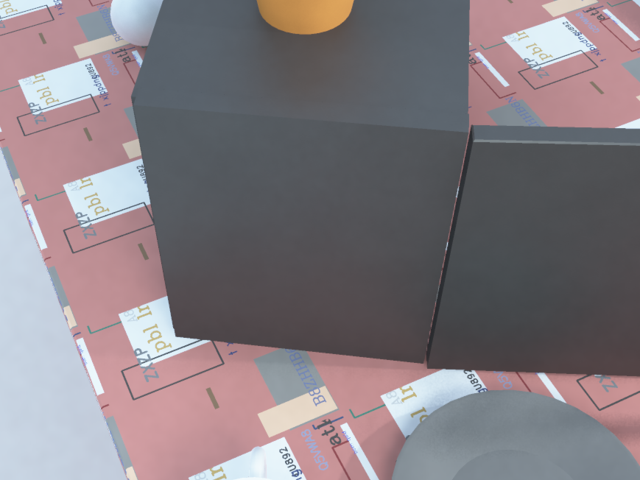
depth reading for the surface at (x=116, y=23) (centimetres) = 97.1
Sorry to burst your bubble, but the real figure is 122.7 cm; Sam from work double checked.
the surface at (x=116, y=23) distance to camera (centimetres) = 122.7
